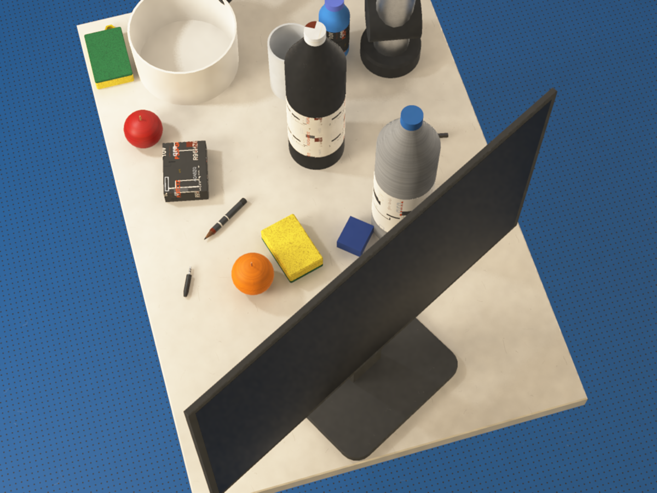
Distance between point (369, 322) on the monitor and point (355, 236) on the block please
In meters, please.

0.32 m

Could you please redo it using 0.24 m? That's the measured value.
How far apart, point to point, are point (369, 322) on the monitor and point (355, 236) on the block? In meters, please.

0.24 m

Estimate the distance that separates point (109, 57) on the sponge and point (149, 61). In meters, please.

0.05 m

